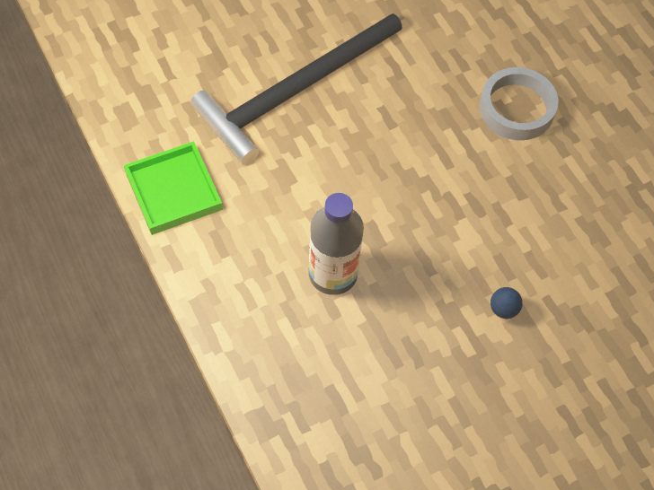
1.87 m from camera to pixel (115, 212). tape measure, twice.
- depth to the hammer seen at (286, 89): 1.11 m
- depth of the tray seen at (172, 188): 1.07 m
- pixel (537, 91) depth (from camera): 1.13 m
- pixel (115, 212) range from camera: 1.87 m
